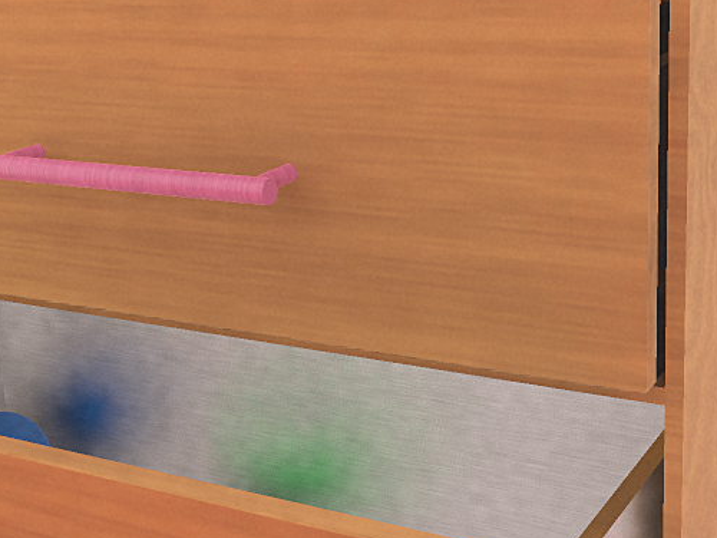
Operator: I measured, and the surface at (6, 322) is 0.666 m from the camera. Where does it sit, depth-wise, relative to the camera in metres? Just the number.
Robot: 0.666
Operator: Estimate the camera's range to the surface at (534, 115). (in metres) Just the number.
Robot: 0.407
